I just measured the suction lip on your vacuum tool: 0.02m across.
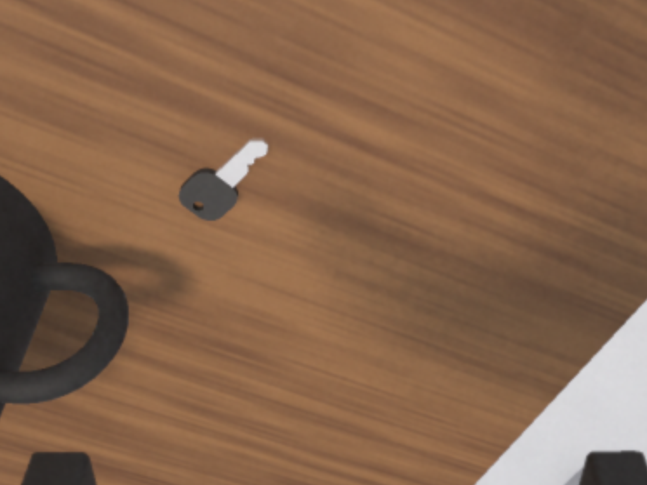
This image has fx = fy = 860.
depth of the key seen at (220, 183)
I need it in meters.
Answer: Approx. 0.304m
